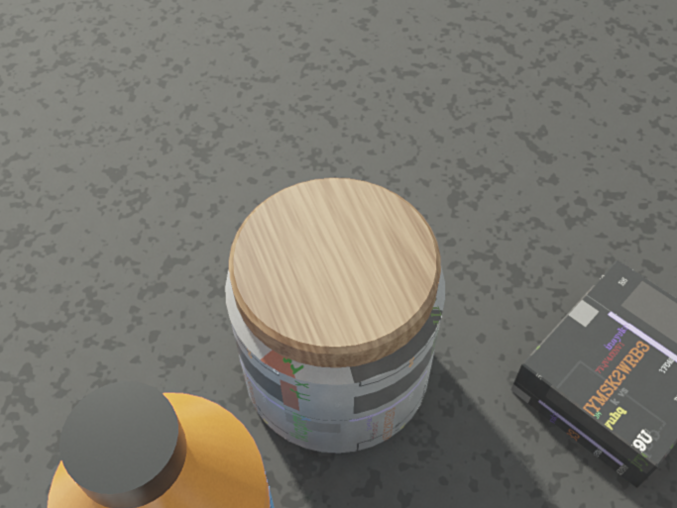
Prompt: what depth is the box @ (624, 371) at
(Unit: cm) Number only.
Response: 34.4

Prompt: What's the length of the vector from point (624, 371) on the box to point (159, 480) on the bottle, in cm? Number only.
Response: 23

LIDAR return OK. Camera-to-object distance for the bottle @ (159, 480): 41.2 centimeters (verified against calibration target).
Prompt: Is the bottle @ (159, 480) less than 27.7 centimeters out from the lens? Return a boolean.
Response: false

